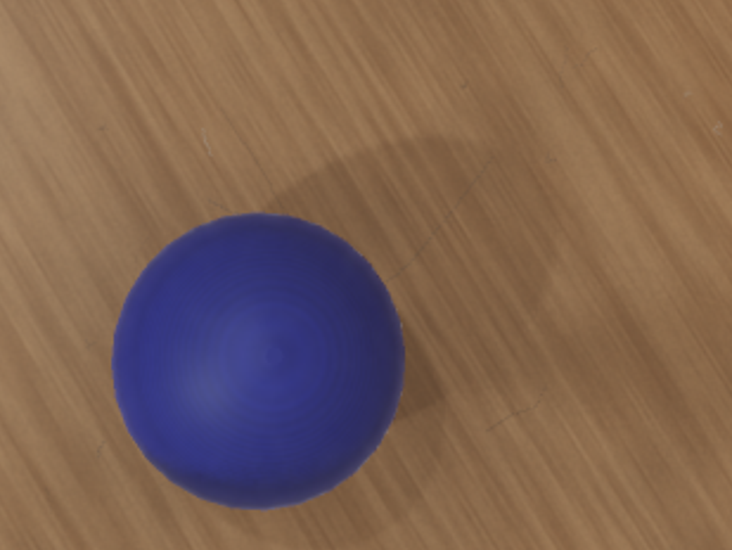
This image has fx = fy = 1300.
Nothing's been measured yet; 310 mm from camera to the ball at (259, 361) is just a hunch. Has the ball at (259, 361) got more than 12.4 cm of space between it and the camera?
Yes
